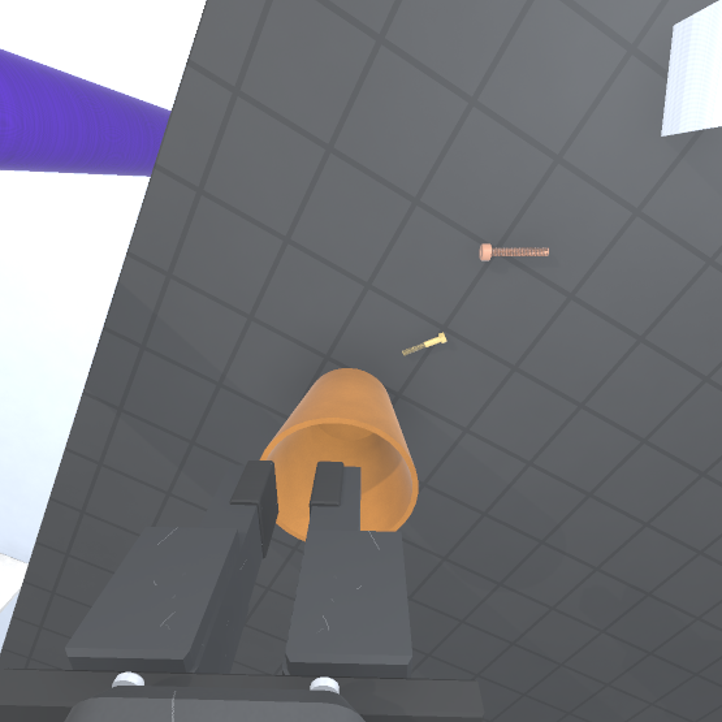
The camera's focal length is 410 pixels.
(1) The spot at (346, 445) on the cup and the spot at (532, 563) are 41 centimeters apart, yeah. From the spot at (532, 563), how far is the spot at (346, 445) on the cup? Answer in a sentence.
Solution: A string stretched from the spot at (346, 445) on the cup to the spot at (532, 563) would measure 41 centimeters.
